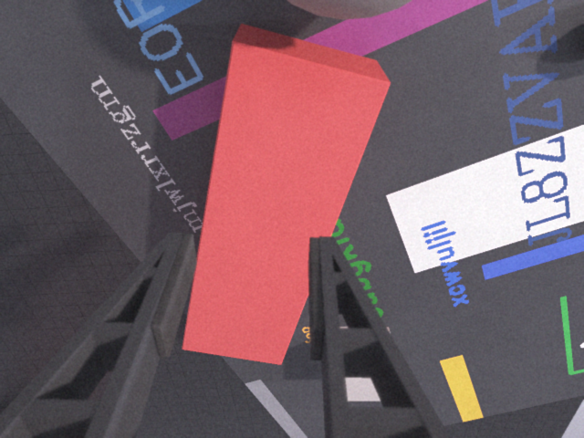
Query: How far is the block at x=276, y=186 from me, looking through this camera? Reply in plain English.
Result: About 167 millimeters.
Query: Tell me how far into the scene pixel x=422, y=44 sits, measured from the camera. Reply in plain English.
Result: I'd say 165 millimeters.
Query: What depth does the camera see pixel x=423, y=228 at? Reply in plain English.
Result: That's 217 millimeters.
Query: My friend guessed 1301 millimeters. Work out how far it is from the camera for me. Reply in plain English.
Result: It's 217 millimeters away.
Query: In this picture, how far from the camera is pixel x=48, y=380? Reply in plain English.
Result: Somewhere near 70 millimeters.
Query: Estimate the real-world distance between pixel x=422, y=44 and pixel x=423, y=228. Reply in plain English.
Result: That's roughly 91 millimeters.
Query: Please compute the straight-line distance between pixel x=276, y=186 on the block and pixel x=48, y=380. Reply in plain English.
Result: Estimated: 110 millimeters.
